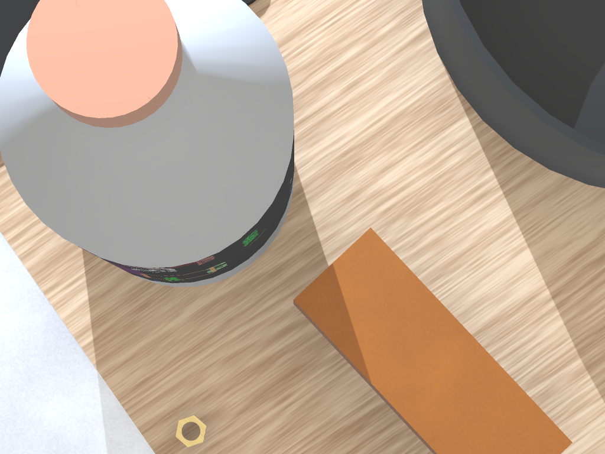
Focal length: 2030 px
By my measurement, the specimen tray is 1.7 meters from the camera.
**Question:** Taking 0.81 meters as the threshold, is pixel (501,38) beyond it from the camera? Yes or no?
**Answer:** No

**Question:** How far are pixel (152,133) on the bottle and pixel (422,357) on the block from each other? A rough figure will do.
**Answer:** Roughly 0.23 meters

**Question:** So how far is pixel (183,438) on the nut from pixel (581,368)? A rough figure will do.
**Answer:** Roughly 0.14 meters

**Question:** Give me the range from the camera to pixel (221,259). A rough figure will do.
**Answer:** Roughly 0.59 meters

